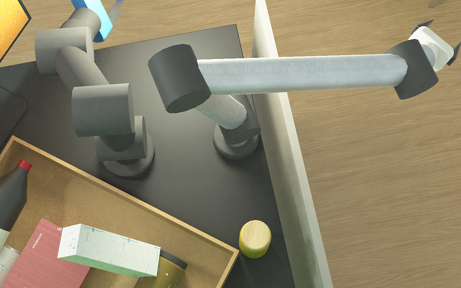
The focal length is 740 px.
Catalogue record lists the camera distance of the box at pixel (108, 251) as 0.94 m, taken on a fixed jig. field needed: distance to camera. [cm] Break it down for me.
Distance from the camera = 94.0 cm (as stated)
So the depth is 94.0 cm.
